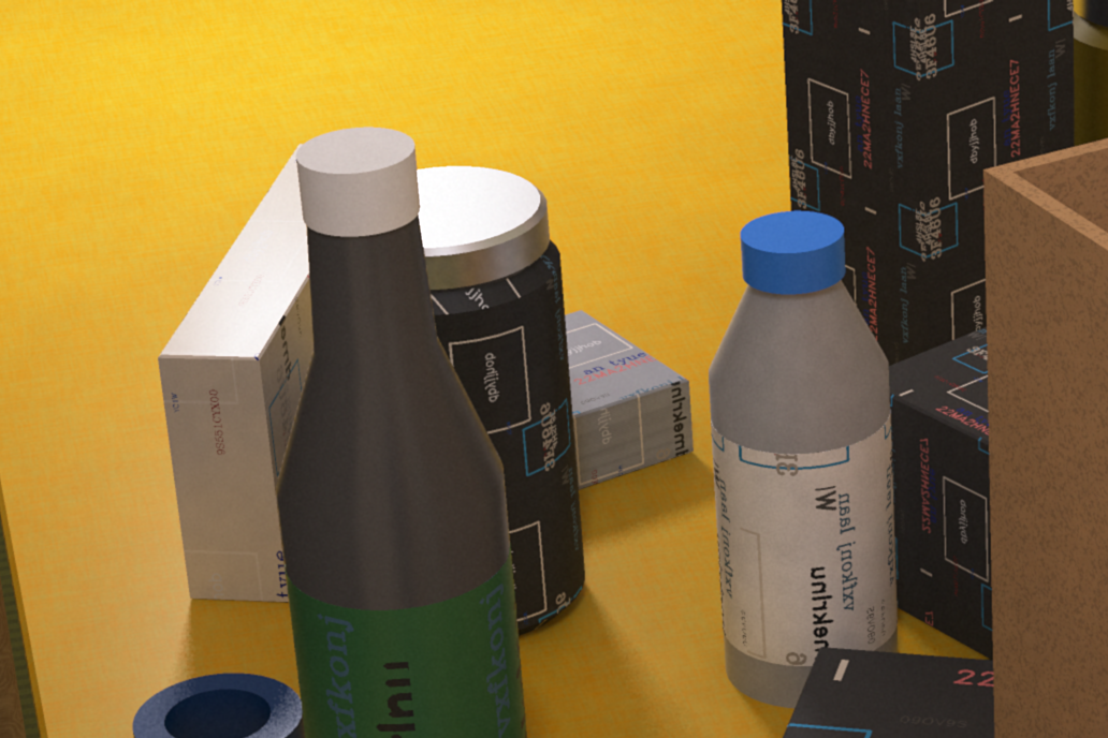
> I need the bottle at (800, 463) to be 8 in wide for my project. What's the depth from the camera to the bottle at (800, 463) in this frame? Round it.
42 in
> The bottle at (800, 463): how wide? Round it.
2 in
